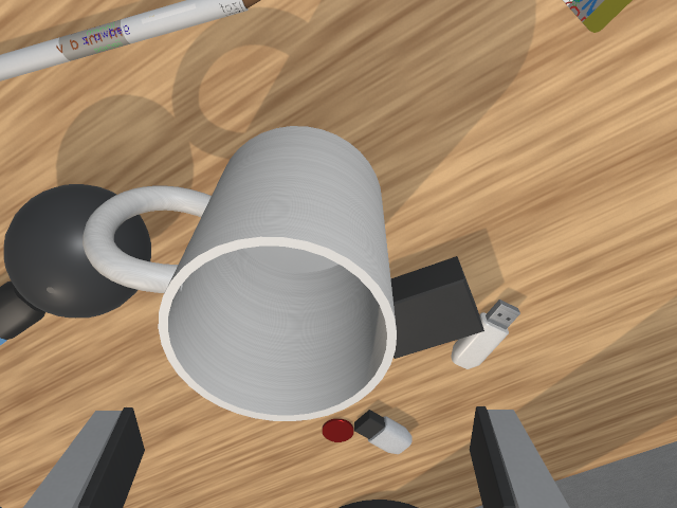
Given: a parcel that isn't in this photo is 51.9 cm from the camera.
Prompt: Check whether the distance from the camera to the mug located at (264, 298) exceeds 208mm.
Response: Yes

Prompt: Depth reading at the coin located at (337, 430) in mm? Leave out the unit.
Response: 331

